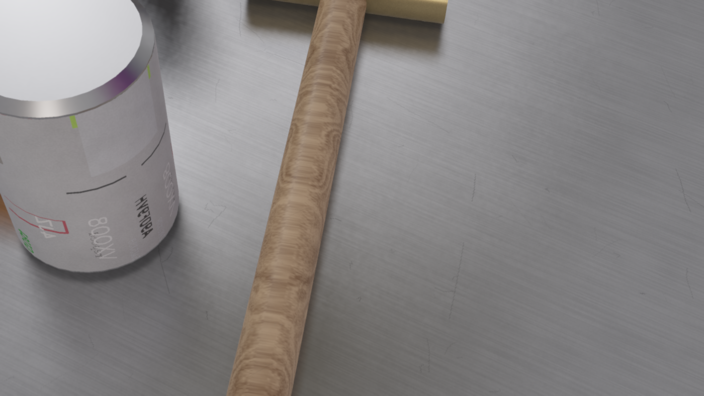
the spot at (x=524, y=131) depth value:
48 centimeters
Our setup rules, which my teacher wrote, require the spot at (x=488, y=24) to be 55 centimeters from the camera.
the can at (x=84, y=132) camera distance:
34 centimeters
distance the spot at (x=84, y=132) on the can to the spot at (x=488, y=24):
26 centimeters
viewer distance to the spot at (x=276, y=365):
37 centimeters
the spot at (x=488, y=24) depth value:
52 centimeters
